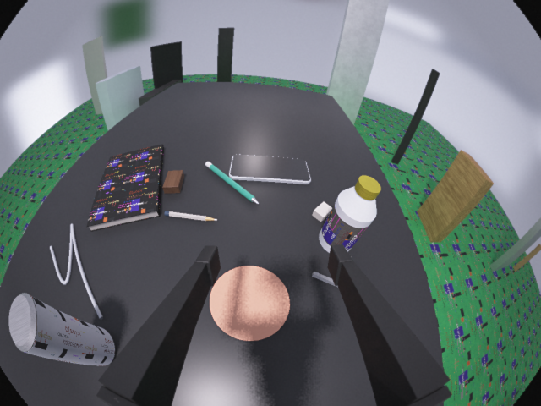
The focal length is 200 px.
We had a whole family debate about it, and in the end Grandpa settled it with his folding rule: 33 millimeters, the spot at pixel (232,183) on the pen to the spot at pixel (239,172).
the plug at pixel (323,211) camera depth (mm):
317
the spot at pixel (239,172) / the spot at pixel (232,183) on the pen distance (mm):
33
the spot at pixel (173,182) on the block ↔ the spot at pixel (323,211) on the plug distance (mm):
264
